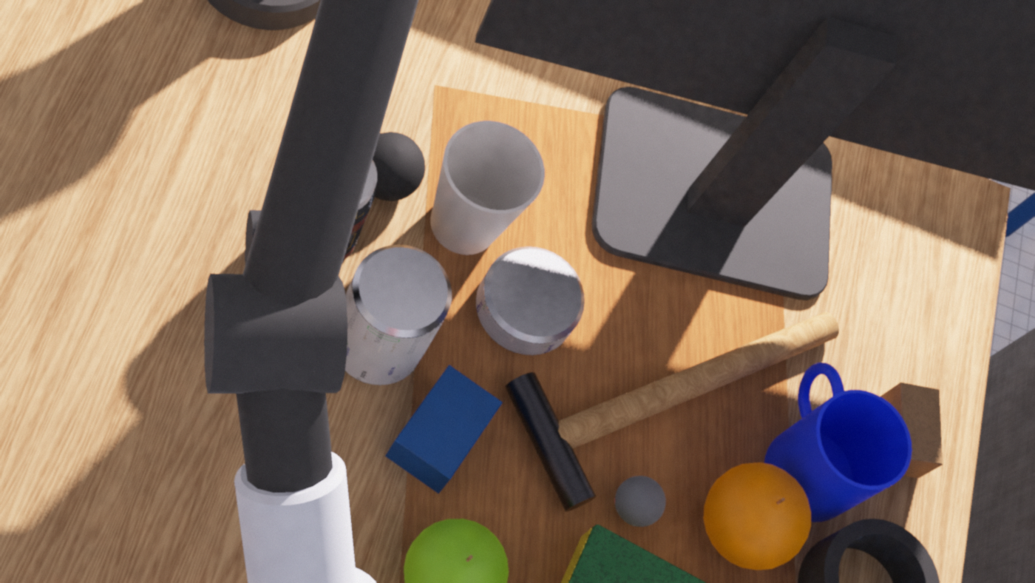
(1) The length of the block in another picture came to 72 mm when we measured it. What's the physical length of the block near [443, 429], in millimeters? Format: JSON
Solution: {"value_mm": 85}
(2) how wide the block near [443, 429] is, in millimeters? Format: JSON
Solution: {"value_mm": 51}
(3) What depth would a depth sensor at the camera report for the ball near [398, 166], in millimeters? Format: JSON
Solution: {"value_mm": 1172}
